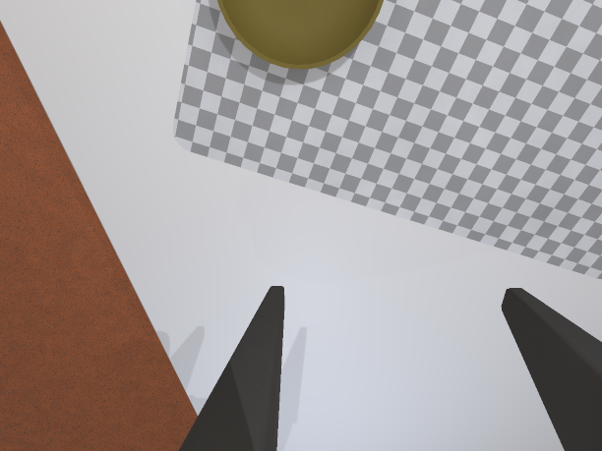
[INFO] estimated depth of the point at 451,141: 341 millimeters
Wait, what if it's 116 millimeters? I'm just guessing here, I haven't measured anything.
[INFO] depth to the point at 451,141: 341 millimeters
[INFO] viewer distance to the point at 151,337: 1645 millimeters
